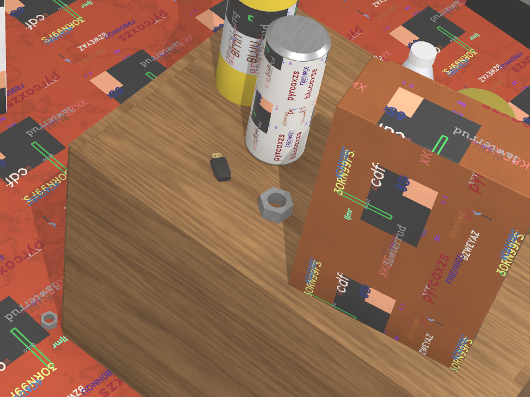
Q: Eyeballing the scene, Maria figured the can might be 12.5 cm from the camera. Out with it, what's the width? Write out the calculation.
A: Distance from the camera ≈ 103.1 cm
Edge pixels: (256, 82), (317, 97)
Apparent span = √((317 − 256)² + (97 − 82)²) = 63 px
Focal length ≈ 1250 px
Physical span = distance from the camera × apparent span ÷ focal length = 103.1 × 63 ÷ 1250 = 5.2 cm
